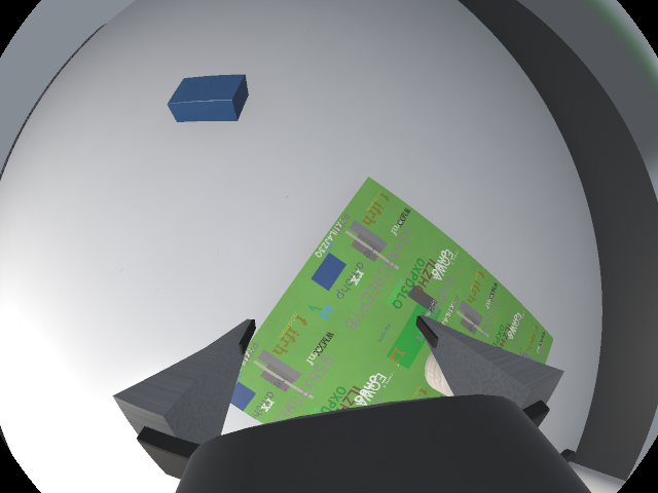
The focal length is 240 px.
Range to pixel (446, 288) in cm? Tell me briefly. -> Roughly 14.4cm.
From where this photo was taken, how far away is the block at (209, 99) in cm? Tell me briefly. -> About 13.7cm.
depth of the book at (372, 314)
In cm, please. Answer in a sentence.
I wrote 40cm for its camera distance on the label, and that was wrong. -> It's 13.4cm away.
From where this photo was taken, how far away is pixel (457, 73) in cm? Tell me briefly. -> Roughly 22.9cm.
